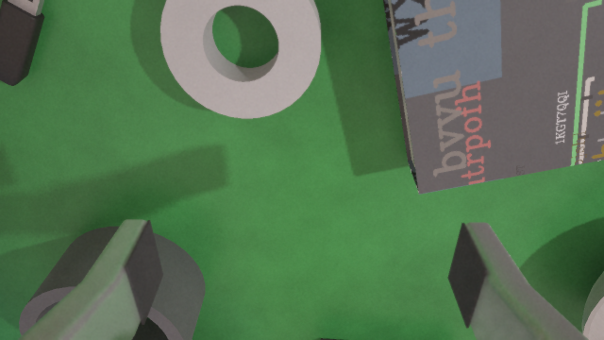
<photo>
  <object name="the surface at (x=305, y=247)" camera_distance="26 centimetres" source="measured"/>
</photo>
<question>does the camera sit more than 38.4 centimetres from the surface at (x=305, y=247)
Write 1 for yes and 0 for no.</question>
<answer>0</answer>
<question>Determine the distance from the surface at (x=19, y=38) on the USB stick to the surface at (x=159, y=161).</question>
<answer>Around 8.3 centimetres</answer>
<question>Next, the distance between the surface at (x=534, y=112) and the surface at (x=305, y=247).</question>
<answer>Around 14.4 centimetres</answer>
